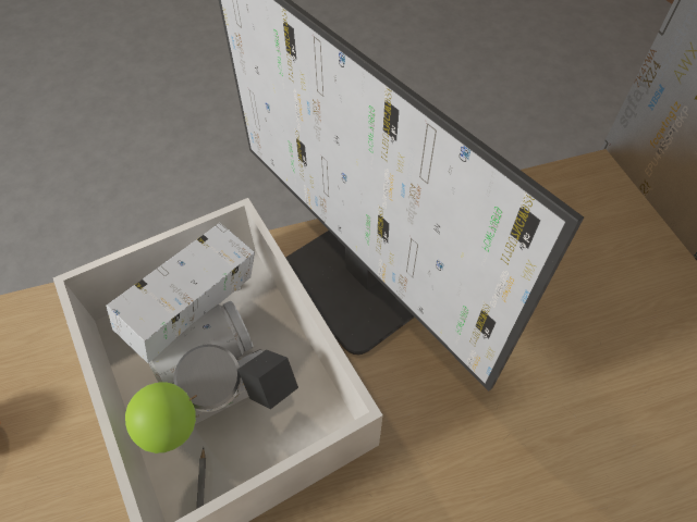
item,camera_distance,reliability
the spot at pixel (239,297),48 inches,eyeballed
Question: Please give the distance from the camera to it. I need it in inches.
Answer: 35.6 inches

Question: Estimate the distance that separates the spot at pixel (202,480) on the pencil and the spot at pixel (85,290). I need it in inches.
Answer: 12.8 inches

